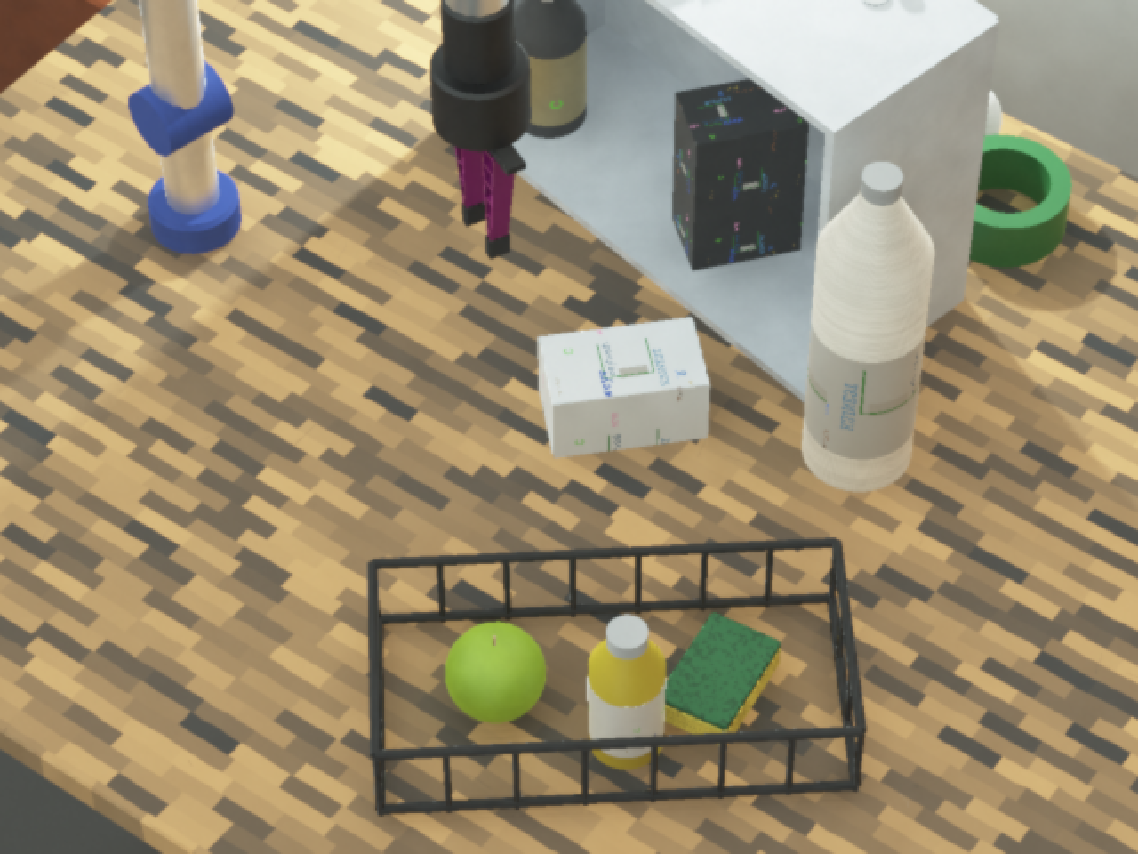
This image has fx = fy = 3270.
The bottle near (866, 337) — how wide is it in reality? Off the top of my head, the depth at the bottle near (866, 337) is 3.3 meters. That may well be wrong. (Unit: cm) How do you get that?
Depth ≈ 247.7 cm
Edges: (812, 321), (925, 331)
Size in pixels = √((925 − 812)² + (331 − 321)²) = 113 px
Actual size = depth × size in pixels ÷ focal length = 247.7 × 113 ÷ 3270 = 8.6 cm
